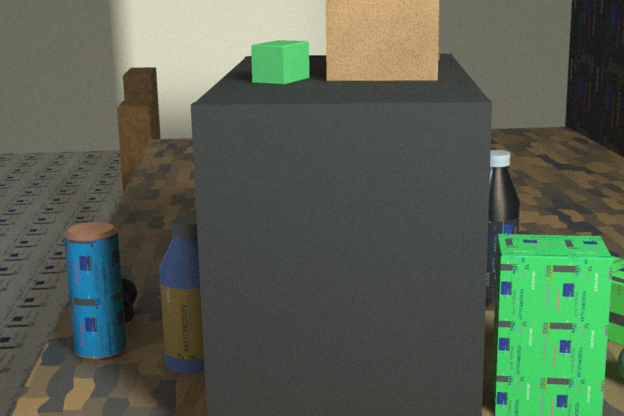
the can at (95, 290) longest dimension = 14 centimetres
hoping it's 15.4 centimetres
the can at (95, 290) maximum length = 14 centimetres
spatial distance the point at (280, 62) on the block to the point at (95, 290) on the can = 31 centimetres
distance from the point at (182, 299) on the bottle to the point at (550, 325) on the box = 34.4 centimetres
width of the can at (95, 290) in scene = 5.2 centimetres
